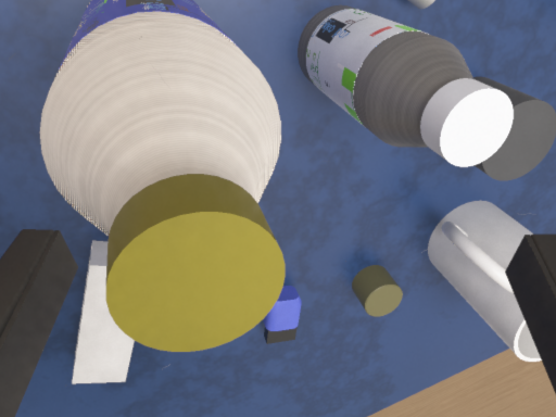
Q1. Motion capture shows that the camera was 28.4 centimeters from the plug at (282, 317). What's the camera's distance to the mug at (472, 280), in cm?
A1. approximately 27.2 centimeters

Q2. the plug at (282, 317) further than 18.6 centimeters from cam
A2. yes

